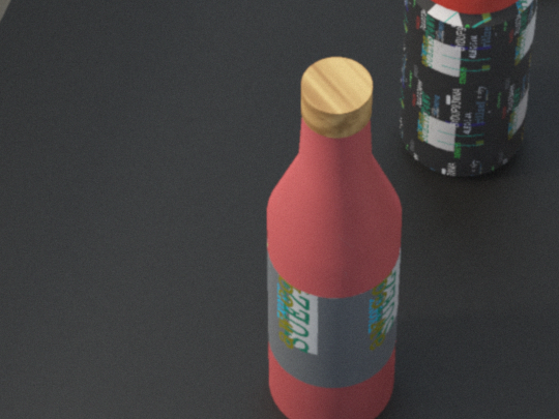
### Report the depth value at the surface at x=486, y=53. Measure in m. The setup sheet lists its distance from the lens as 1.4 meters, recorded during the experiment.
1.4

